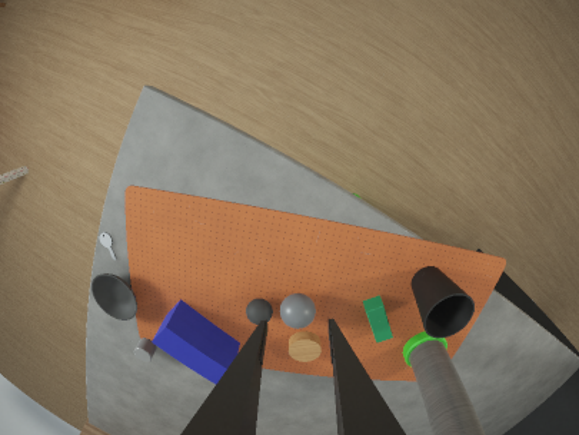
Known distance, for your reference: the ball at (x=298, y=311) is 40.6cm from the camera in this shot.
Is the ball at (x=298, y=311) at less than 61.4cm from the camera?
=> yes
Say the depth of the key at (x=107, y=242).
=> ~43.4cm
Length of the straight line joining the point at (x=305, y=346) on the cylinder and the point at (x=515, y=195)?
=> ~154cm
